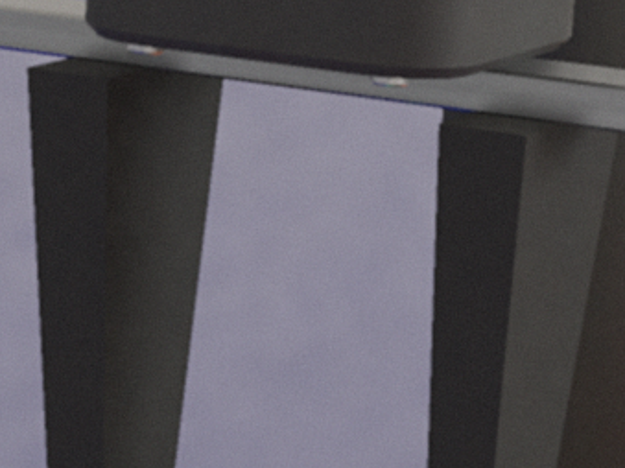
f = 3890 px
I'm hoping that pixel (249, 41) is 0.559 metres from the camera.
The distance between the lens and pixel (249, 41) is 0.489 metres.
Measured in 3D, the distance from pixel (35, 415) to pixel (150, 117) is 3.099 metres.
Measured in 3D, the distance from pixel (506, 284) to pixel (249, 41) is 0.045 metres.
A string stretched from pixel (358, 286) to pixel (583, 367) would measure 2.691 metres.
